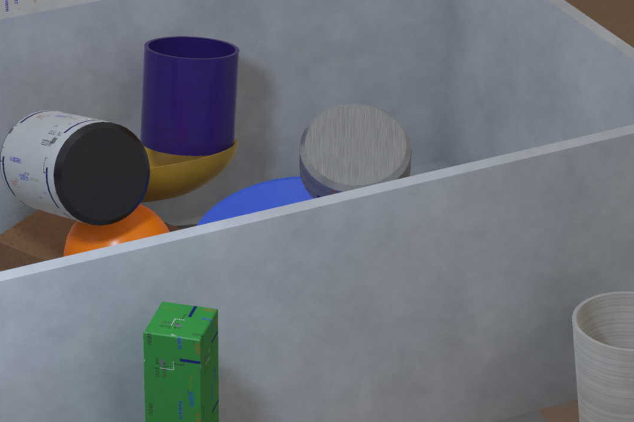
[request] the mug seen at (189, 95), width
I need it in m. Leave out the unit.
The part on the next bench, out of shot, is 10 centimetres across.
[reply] 0.07
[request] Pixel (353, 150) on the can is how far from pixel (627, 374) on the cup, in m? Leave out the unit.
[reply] 0.28
